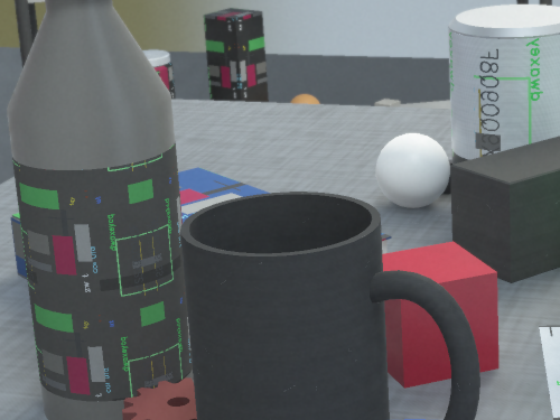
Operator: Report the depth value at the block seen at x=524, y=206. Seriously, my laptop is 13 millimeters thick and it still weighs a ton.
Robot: About 755 millimeters
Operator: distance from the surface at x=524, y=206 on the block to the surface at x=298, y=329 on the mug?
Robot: About 273 millimeters
